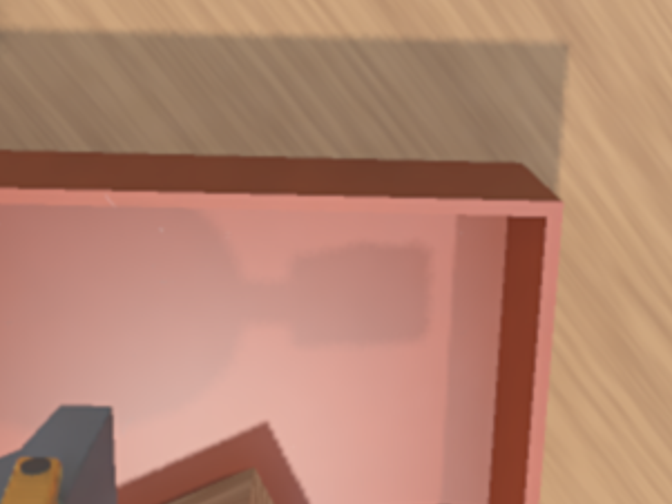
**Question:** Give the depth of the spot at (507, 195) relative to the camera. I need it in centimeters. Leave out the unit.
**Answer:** 27

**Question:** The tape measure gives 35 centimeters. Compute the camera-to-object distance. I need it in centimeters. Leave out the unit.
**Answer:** 35

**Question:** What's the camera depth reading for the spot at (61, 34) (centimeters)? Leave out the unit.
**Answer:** 40

